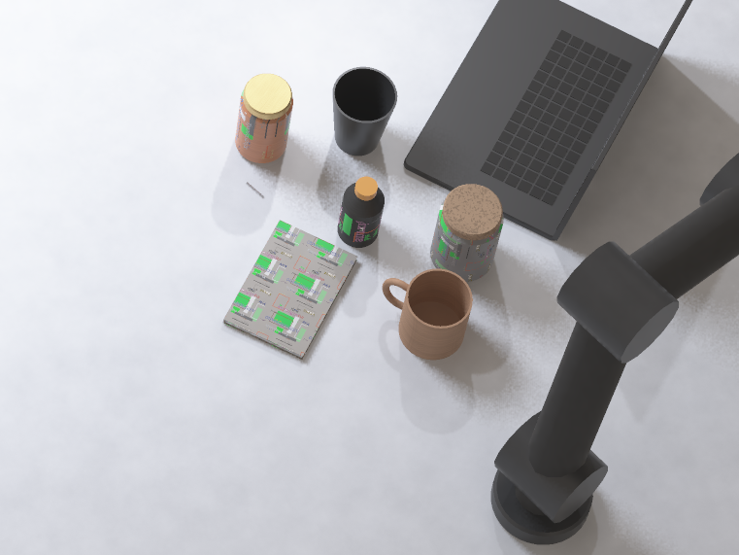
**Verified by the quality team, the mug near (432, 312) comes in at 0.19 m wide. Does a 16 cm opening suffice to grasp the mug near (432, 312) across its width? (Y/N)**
N

